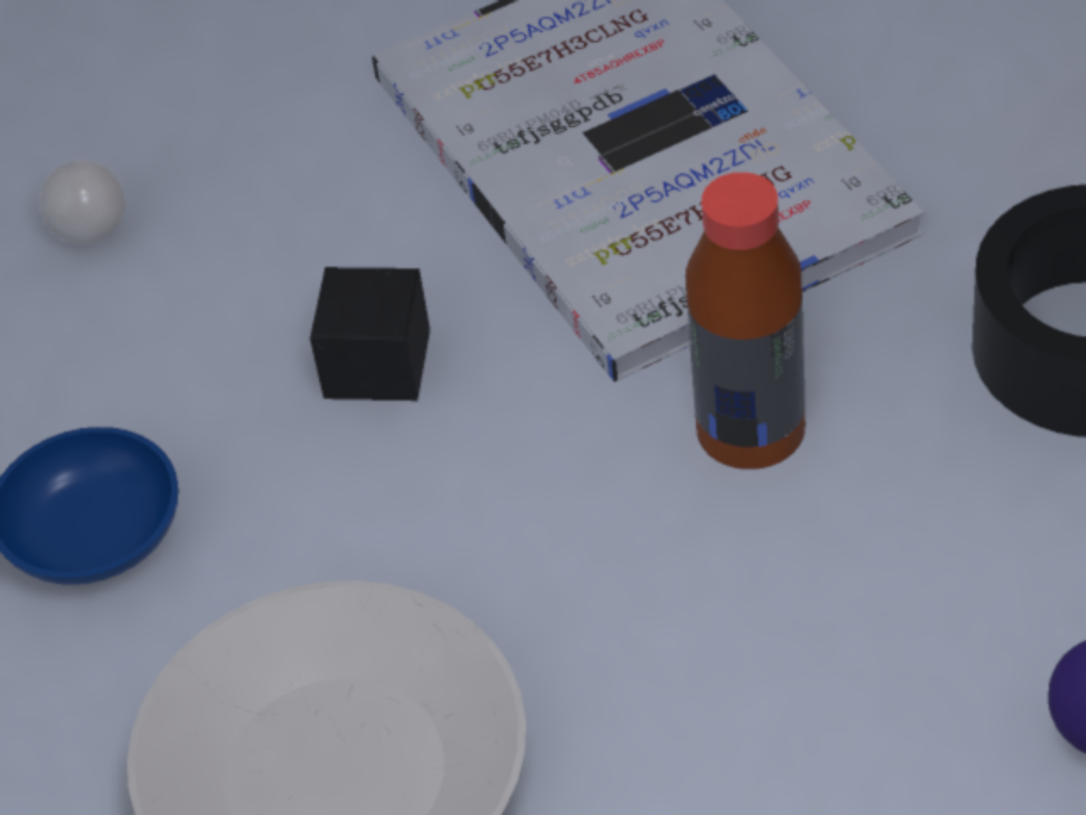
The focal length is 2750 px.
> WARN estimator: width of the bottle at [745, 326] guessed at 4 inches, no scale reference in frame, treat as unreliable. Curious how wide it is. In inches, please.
about 2 inches
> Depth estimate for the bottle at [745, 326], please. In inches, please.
about 43 inches
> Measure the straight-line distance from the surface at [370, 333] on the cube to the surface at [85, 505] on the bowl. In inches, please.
about 6 inches
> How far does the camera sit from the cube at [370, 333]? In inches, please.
about 46 inches
